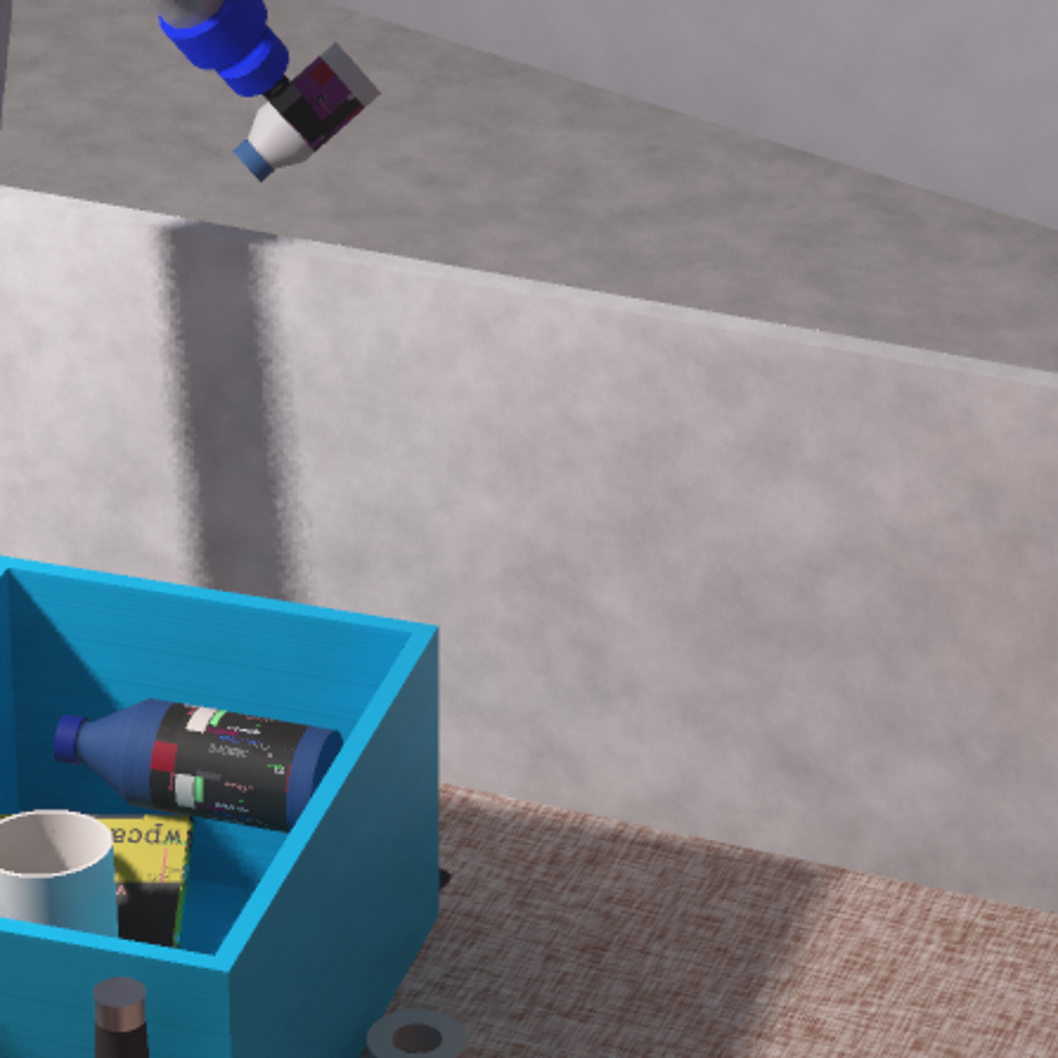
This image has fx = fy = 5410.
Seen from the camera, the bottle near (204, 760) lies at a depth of 10.9 feet.
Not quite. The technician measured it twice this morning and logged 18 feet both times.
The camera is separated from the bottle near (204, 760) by 18 feet.
